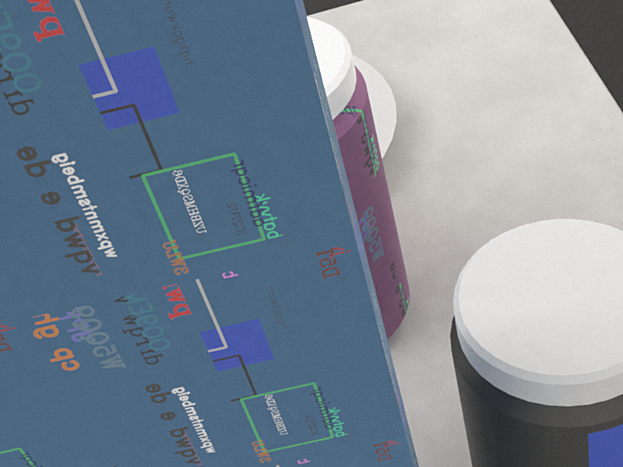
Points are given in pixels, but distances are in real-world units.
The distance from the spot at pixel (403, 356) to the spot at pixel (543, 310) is 15.3 cm.
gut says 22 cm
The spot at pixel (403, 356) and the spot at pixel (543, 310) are 15.3 cm apart.
